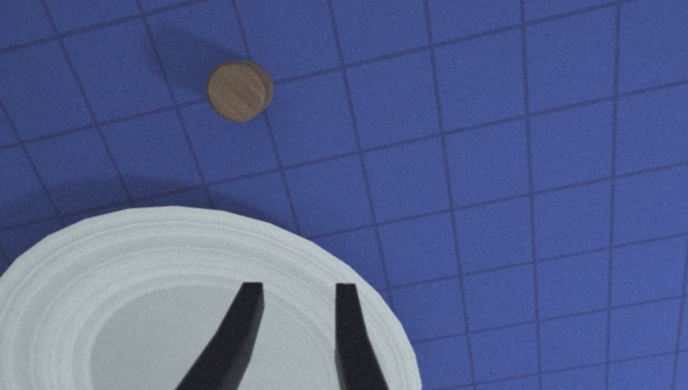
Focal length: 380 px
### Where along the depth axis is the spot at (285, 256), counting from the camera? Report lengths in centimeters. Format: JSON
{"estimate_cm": 20.1}

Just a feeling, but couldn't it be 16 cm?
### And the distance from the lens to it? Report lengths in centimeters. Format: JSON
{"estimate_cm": 20.1}

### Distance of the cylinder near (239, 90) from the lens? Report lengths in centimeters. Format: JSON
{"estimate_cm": 16.2}

